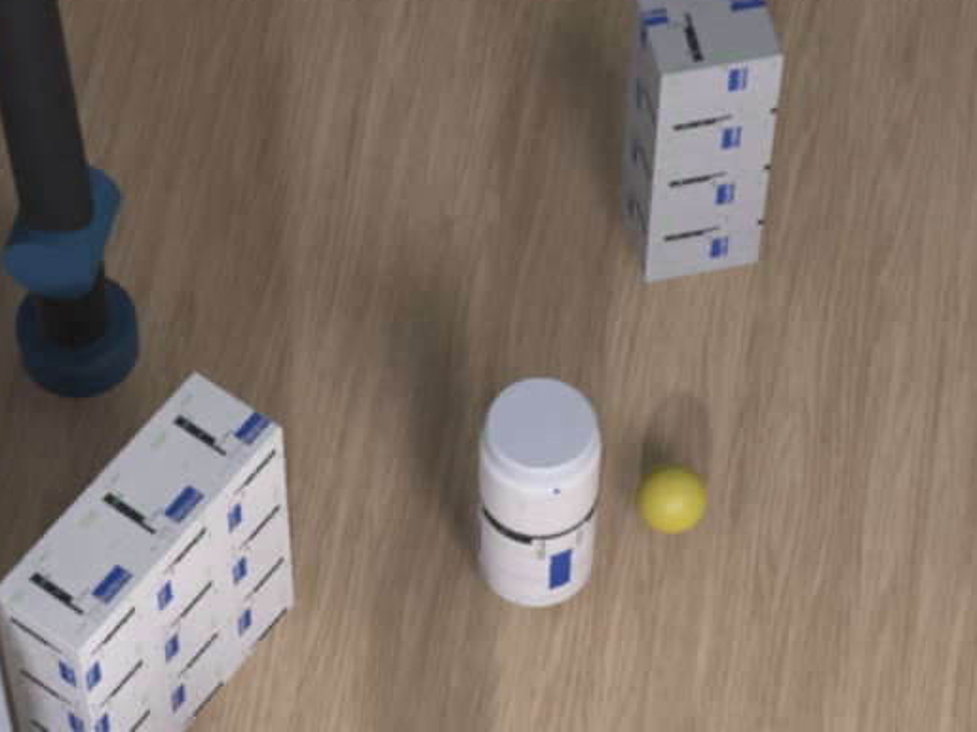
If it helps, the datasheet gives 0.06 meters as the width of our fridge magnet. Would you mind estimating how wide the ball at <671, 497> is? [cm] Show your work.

Distance from the camera ≈ 210.1 cm
Edge pixels: (637, 497), (706, 497)
Size in the image = 706 − 637 = 69 px
Focal length ≈ 3770 px
Real size = distance from the camera × size in the image ÷ focal length = 210.1 × 69 ÷ 3770 = 3.8 cm
